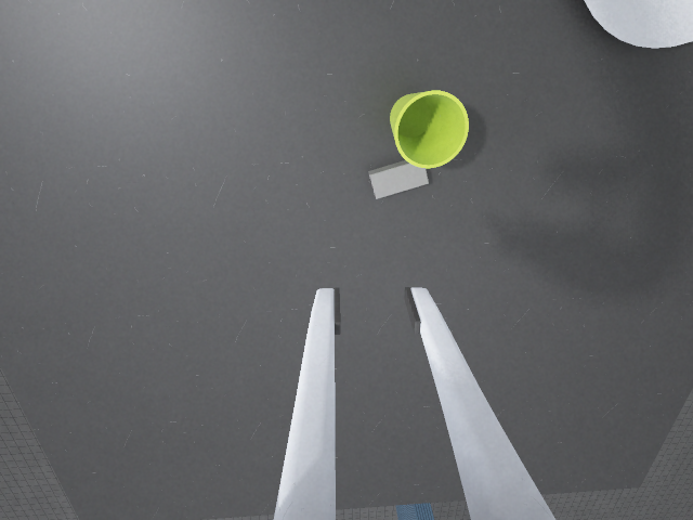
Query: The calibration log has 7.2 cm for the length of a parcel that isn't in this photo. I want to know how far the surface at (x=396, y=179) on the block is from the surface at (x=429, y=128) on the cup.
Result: 6.1 cm
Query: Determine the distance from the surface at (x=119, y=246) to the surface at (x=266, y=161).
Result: 20 cm
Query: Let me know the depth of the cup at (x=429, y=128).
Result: 42.2 cm
